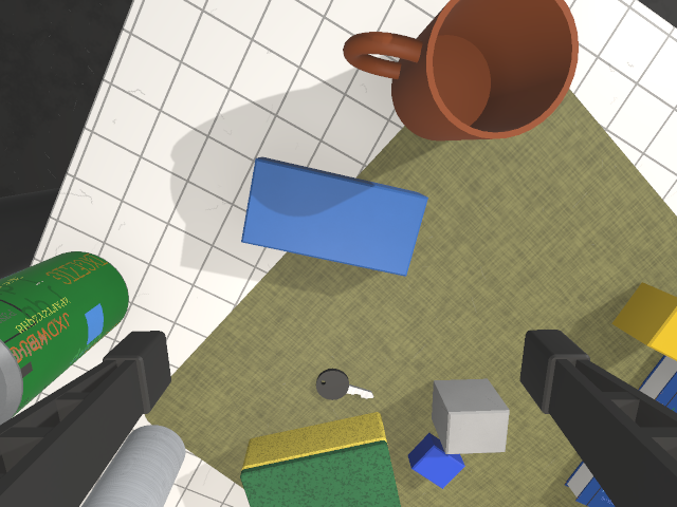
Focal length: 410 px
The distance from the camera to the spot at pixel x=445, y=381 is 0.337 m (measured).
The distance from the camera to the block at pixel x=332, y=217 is 0.268 m.
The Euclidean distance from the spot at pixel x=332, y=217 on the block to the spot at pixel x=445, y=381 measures 0.172 m.
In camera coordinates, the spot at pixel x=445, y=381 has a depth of 0.337 m.
